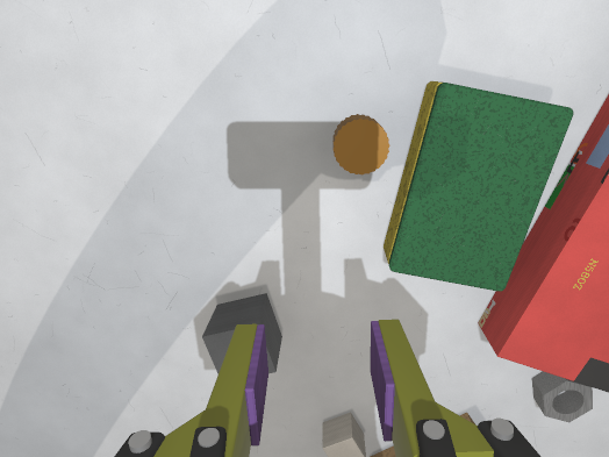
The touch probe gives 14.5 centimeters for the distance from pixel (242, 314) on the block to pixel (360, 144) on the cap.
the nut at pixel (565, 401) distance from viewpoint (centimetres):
32.6
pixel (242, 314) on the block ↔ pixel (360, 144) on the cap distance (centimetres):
14.5
